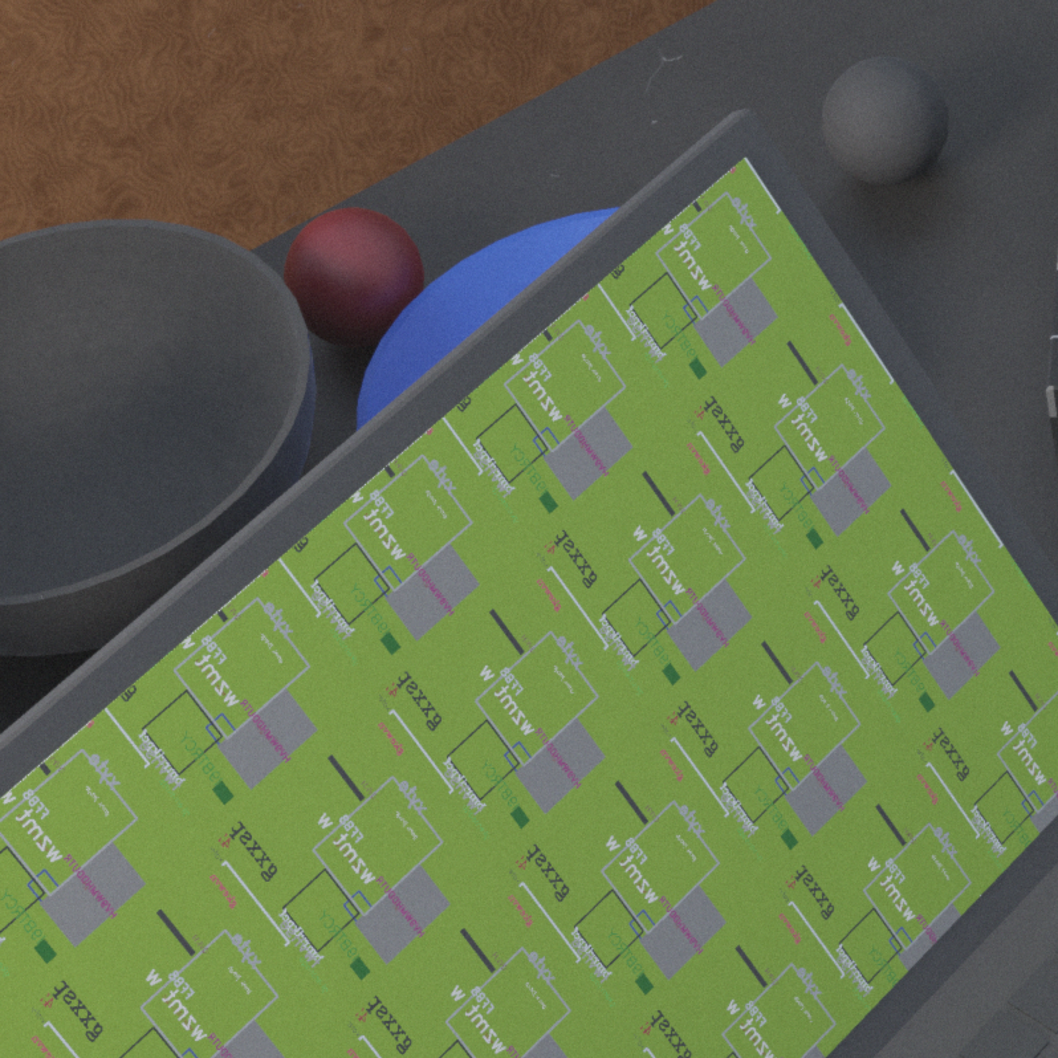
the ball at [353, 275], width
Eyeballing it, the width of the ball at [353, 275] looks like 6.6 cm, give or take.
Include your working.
Distance from the camera ~ 105.2 cm
Opposite edges: (300, 232), (398, 315)
Size in the image = sqrt((398 - 300)**2 + (315 - 232)**2) = 128 px
Focal length ~ 3460 px
True size = distance from the camera * size in the image / focal length = 105.2 * 128 / 3460 = 3.9 cm
